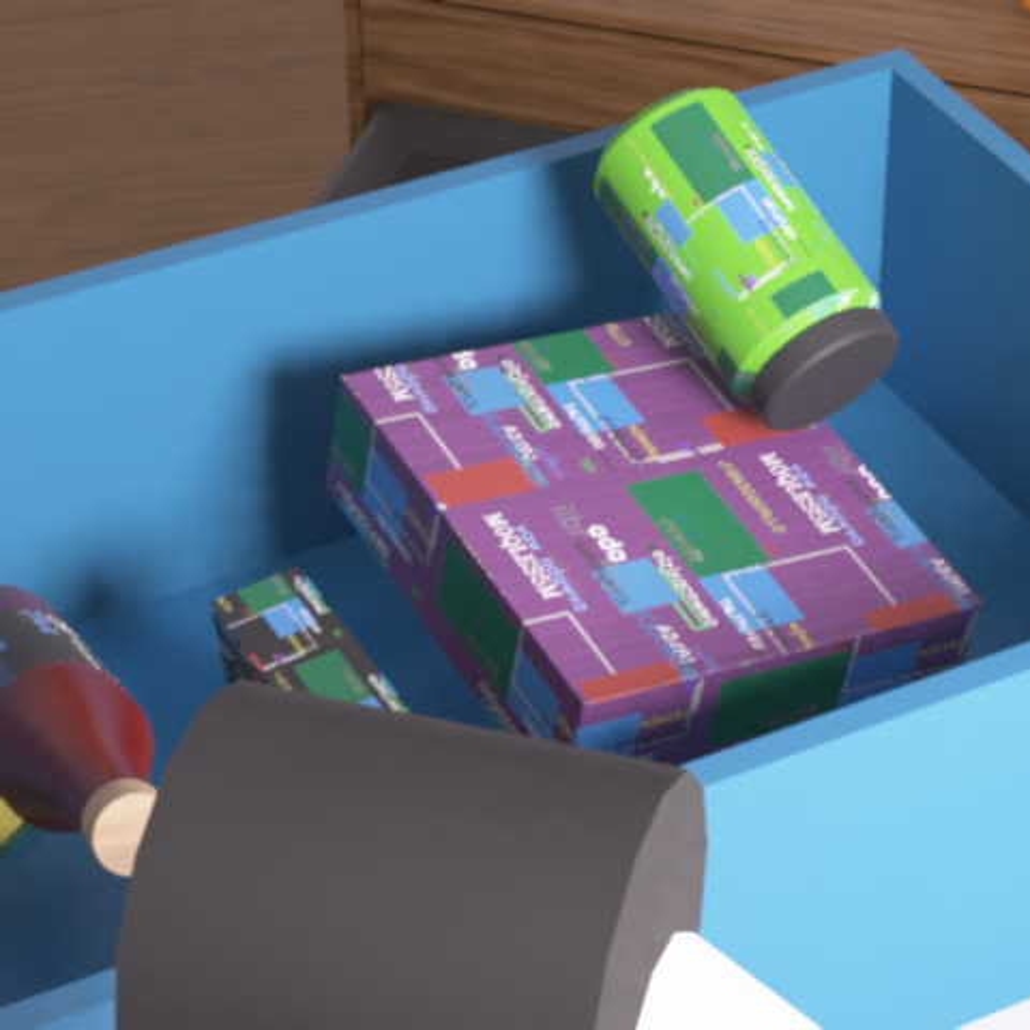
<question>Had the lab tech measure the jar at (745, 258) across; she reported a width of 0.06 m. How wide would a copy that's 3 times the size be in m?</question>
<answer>0.18</answer>
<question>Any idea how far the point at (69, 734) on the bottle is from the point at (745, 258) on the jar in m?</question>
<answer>0.3</answer>
